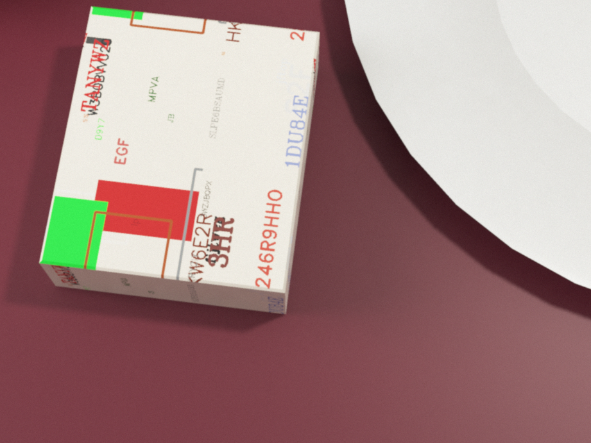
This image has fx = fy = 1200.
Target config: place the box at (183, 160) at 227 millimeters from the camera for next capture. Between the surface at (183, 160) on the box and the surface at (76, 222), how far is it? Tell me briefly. approx 39 millimeters
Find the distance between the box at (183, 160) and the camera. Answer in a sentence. It's about 375 millimeters away.
